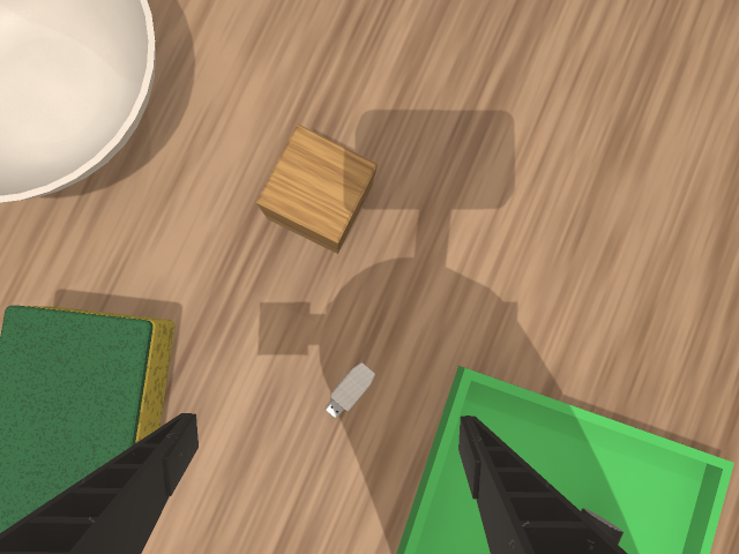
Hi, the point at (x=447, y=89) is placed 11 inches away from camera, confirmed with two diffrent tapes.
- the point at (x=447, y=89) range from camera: 11 inches
